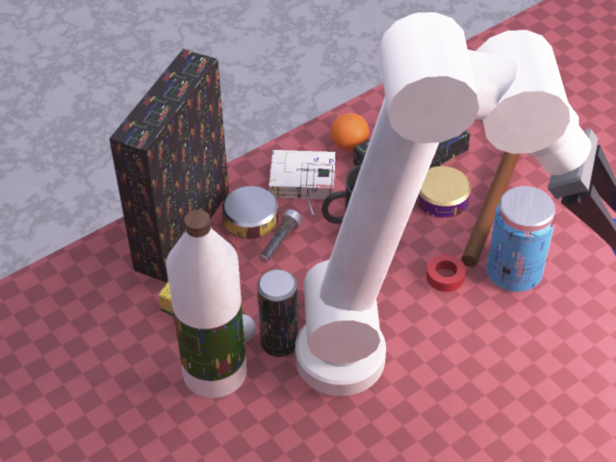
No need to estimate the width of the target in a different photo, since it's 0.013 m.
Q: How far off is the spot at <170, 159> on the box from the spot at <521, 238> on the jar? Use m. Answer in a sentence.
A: A straight line from the spot at <521, 238> on the jar to the spot at <170, 159> on the box would be 0.49 m long.
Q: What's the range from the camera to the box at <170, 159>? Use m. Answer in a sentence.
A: The depth at the box at <170, 159> is 1.56 m.
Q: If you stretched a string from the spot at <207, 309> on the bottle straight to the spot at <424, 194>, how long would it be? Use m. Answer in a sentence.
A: From the spot at <207, 309> on the bottle to the spot at <424, 194> it is 0.48 m.
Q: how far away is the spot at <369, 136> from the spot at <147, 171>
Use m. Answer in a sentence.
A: The Euclidean distance from the spot at <147, 171> to the spot at <369, 136> measures 0.49 m.
